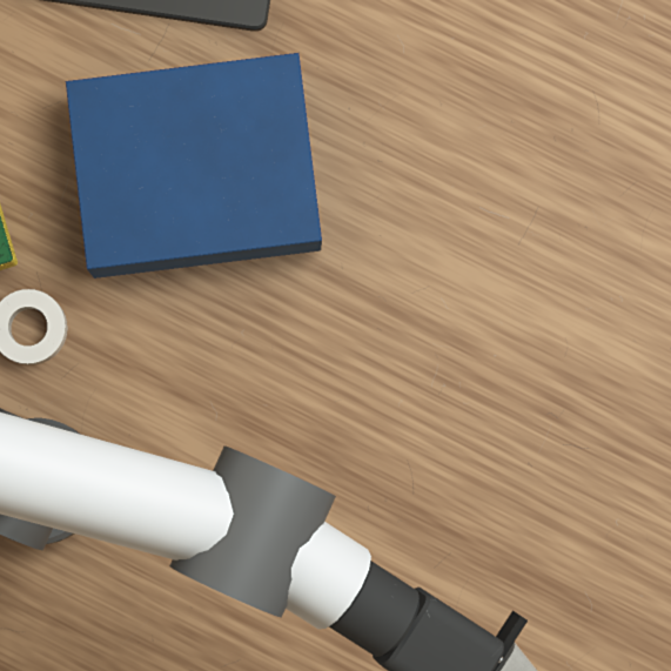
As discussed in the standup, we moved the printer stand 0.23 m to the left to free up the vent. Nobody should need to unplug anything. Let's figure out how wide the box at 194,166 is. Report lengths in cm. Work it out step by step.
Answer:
Depth ≈ 170.3 cm
Opposite edges: (77, 179), (310, 151)
Size in pixels = √((310 − 77)² + (179 − 151)²) = 235 px
Focal length ≈ 2170 px
Physical size = depth × size in pixels ÷ focal length = 170.3 × 235 ÷ 2170 = 18.4 cm
